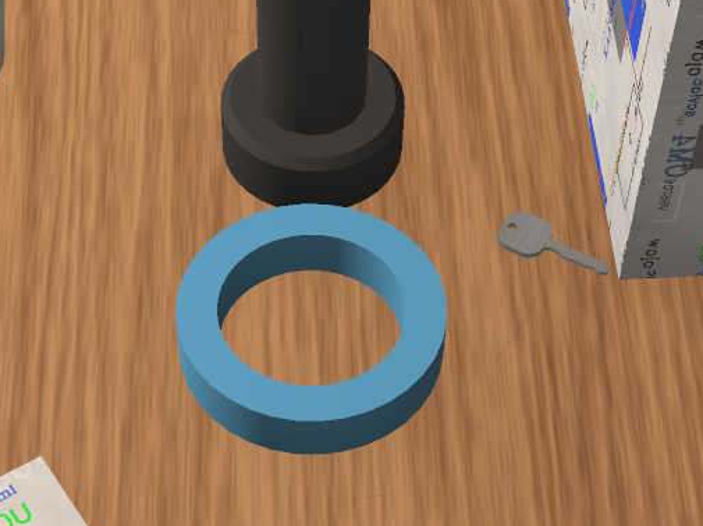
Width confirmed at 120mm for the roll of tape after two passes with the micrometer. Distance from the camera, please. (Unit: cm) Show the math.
Real size: about 12.0 cm, as given
Edge pixels: (177, 329), (444, 329)
Apparent size = 444 - 177 = 267 px
Focal length: about 1970 px
Depth = focal length * real size / apparent size = 1970 * 12.0 / 267 = 88.5 cm
